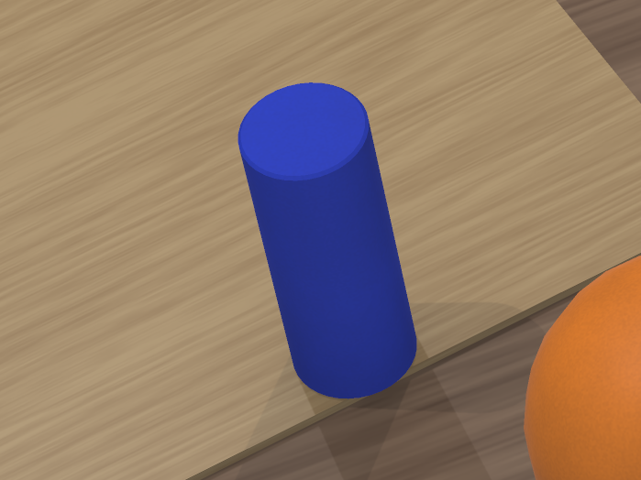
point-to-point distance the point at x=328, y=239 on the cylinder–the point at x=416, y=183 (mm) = 85
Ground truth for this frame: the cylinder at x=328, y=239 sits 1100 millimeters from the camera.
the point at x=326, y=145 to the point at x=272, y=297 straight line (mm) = 84
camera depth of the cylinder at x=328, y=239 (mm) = 1100
